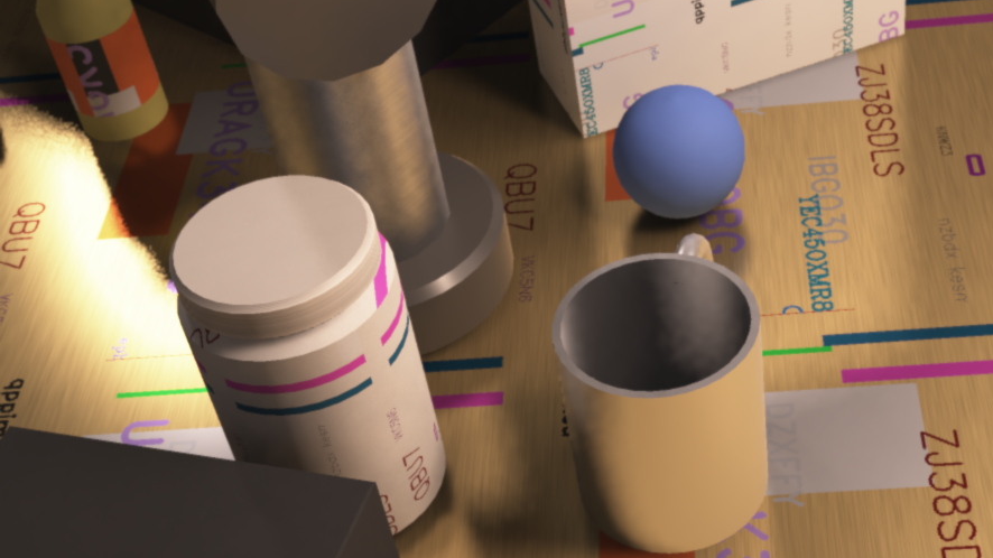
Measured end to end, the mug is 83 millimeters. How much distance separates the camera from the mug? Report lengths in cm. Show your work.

Real span ~ 8.3 cm (your figure)
Endpoints: (643, 254), (695, 550)
Span in pixels = sqrt((695 - 643)**2 + (550 - 254)**2) = 301 px
Focal length ~ 1580 px
Distance from the camera = focal length * real span / span in pixels = 1580 * 8.3 / 301 = 43.6 cm
